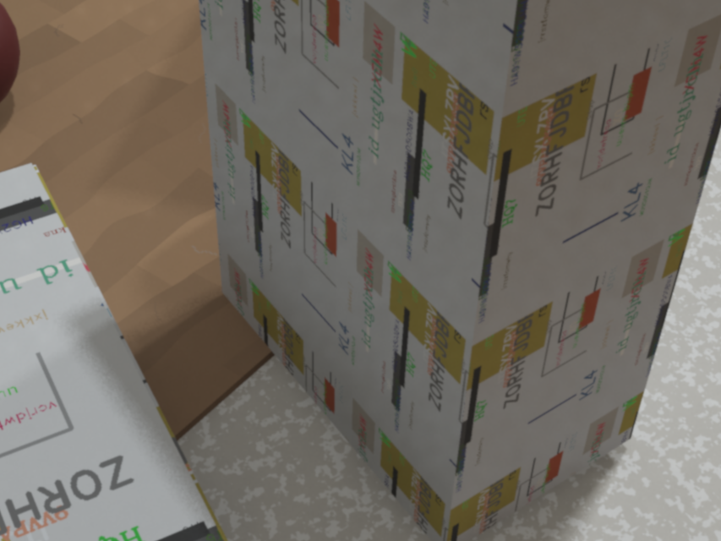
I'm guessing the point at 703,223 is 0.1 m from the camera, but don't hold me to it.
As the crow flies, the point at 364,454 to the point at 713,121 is 0.12 m.
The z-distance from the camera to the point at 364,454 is 0.32 m.
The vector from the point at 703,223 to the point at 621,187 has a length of 0.15 m.
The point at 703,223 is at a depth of 0.38 m.
